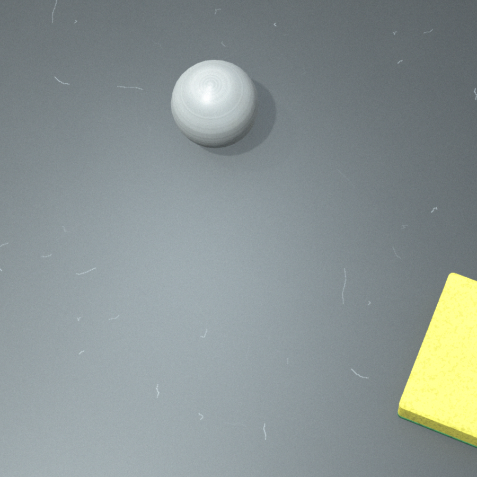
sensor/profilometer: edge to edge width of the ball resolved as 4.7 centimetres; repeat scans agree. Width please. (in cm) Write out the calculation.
Actual size = 4.7 cm (your figure)
No estimate is needed, so the answer is 4.7 cm.
